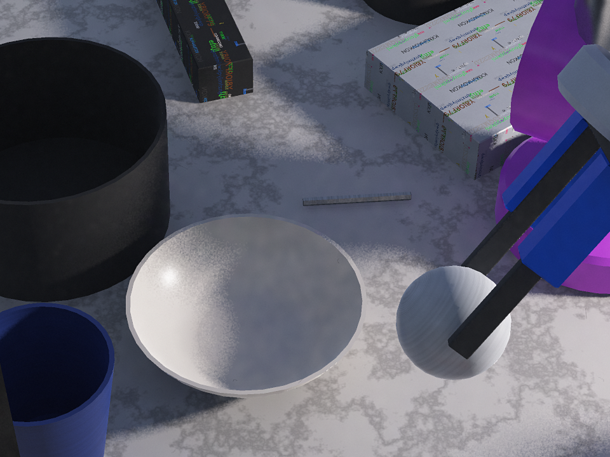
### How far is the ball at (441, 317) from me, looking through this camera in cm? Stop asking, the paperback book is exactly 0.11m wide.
67.3 centimetres.

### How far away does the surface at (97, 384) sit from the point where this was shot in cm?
87.1 centimetres.

